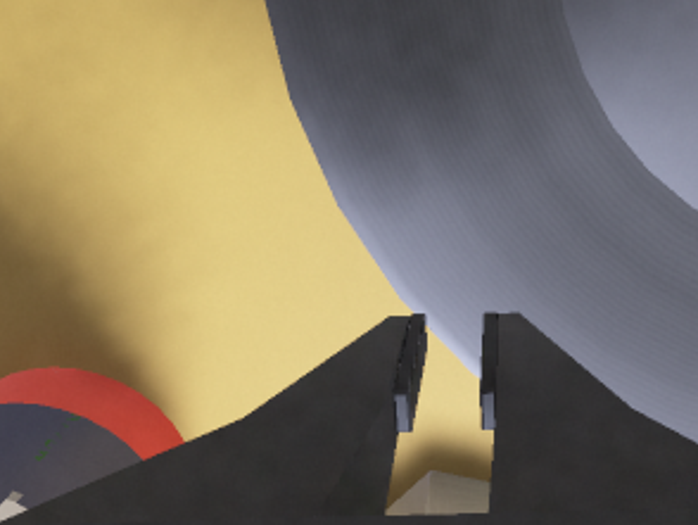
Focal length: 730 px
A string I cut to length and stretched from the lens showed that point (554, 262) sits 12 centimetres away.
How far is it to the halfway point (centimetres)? 6
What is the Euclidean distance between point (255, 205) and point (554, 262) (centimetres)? 5.4
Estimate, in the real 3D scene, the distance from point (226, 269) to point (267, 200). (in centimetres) 1.6
